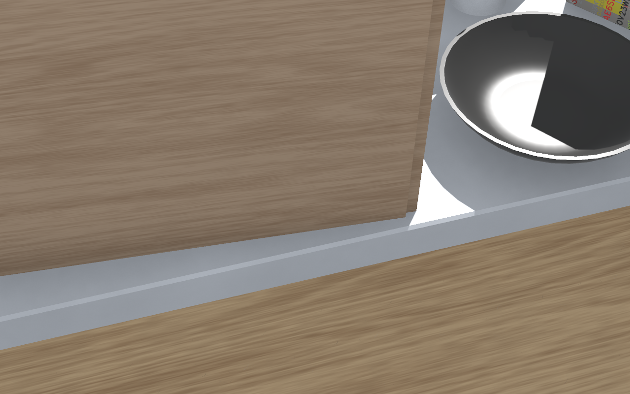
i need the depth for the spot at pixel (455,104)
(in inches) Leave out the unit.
24.2
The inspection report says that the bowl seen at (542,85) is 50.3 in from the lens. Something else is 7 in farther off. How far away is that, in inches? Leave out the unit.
57.3
